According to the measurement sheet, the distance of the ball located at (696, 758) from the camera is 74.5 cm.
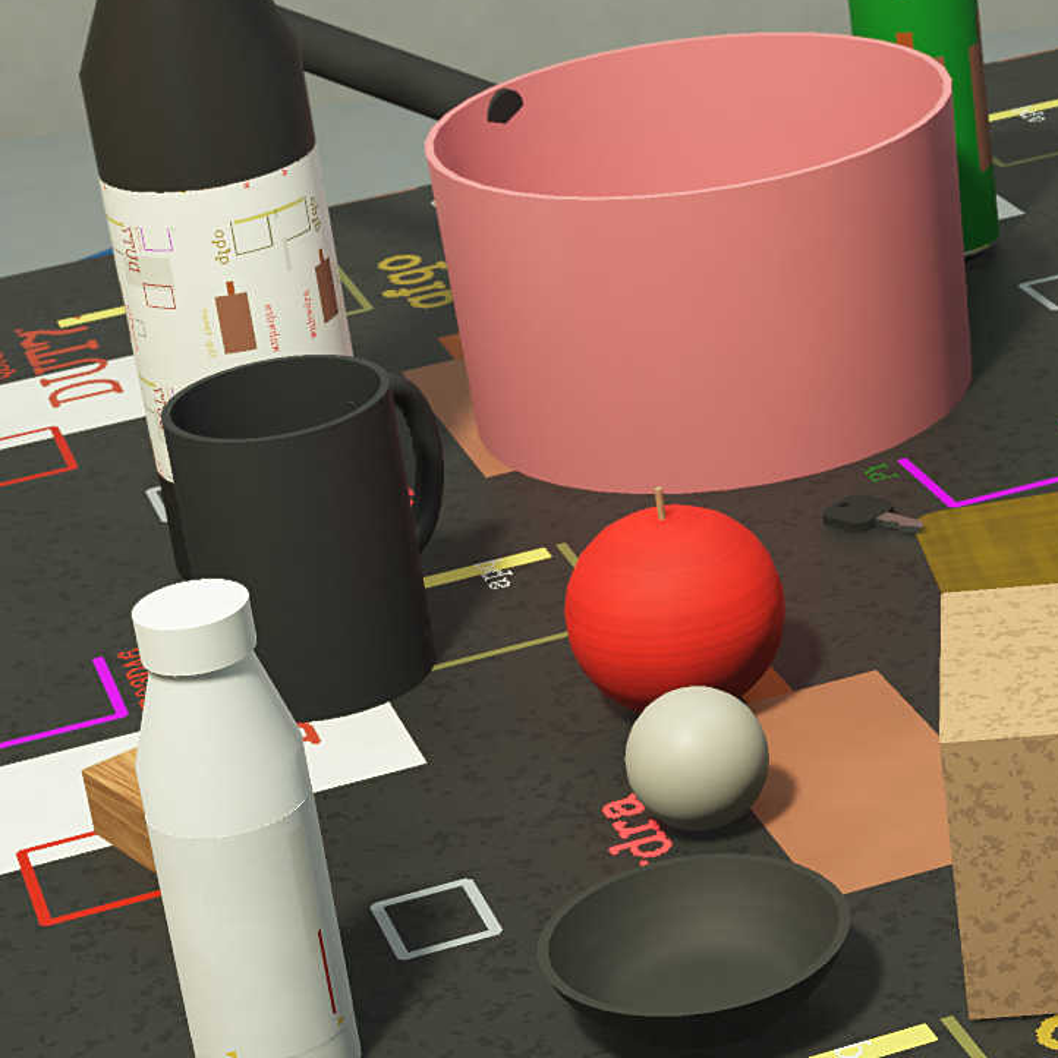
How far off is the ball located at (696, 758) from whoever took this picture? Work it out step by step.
Depth = 74.5 cm (from the question)
There's nothing to calculate: the depth is 74.5 cm.
